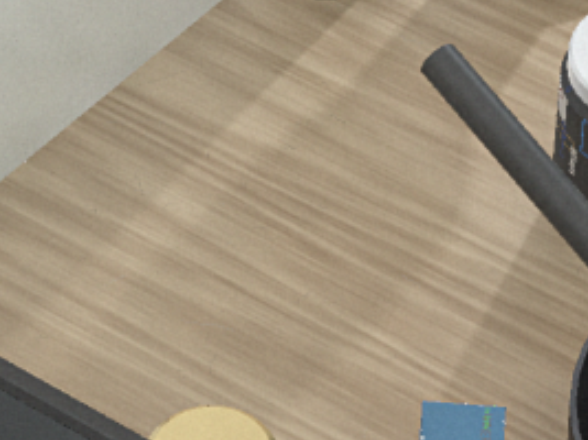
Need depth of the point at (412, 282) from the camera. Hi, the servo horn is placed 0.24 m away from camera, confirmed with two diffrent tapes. 1.91 m
